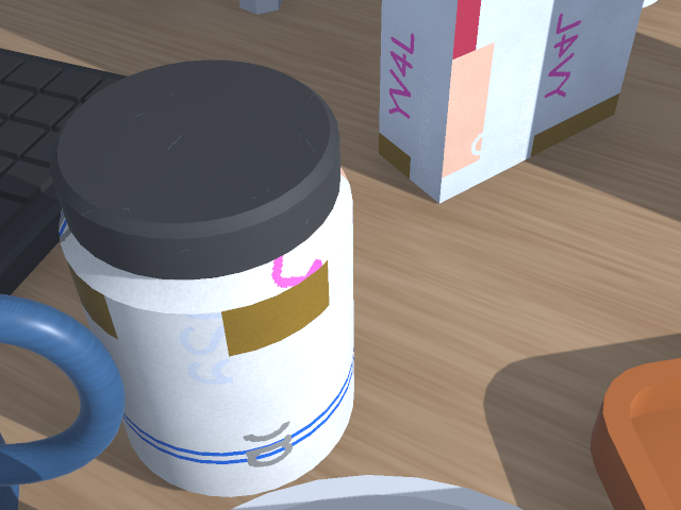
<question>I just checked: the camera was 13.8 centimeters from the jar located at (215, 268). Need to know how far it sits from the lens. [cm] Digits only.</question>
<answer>13.8</answer>
